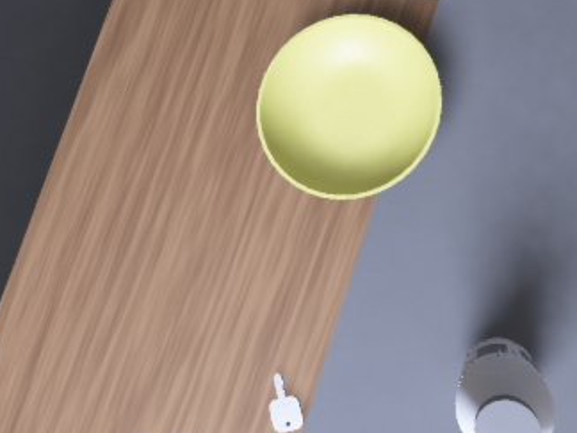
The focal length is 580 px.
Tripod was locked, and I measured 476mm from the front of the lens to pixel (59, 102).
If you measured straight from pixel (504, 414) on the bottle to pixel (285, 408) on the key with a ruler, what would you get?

170mm

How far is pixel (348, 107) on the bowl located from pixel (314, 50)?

40mm

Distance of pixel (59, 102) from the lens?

476mm

